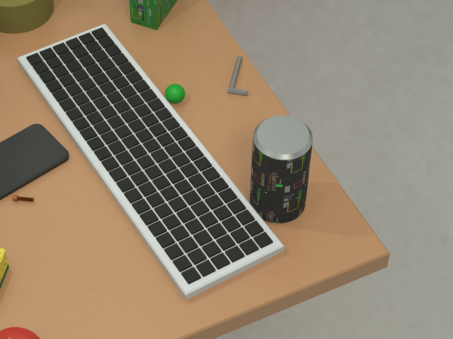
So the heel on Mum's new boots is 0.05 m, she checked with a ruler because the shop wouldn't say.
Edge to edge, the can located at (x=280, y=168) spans 0.06 m.
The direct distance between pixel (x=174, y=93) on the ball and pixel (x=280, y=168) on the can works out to 0.24 m.
